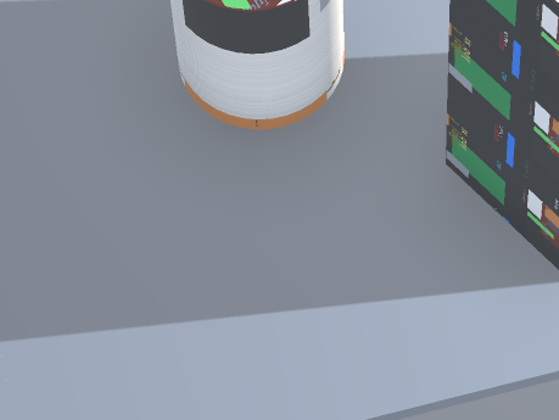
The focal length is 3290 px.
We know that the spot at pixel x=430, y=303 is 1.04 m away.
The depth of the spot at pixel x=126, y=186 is 1.06 m.
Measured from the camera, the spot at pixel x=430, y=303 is 1.04 m away.
